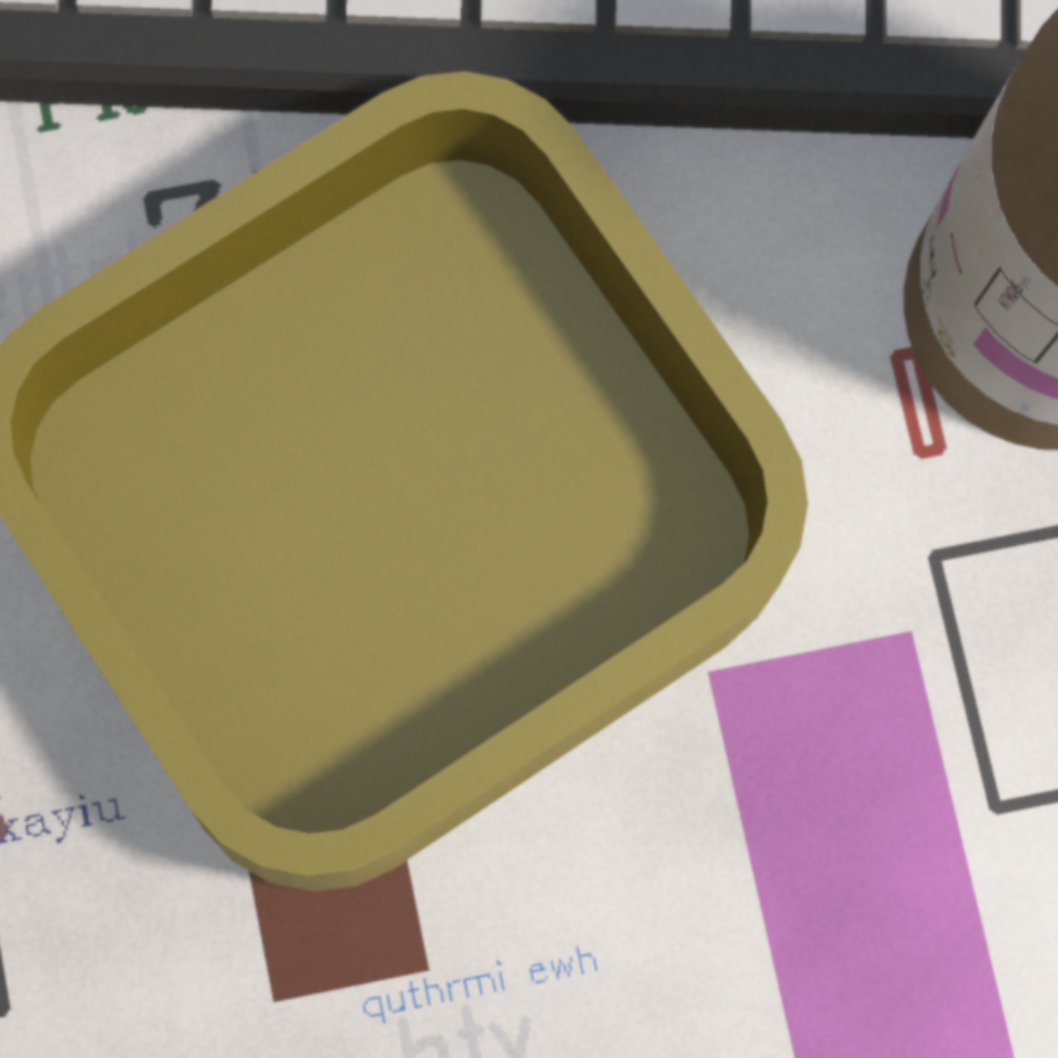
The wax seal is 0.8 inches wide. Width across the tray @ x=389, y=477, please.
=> 3.7 inches
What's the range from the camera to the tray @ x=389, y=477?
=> 16.4 inches
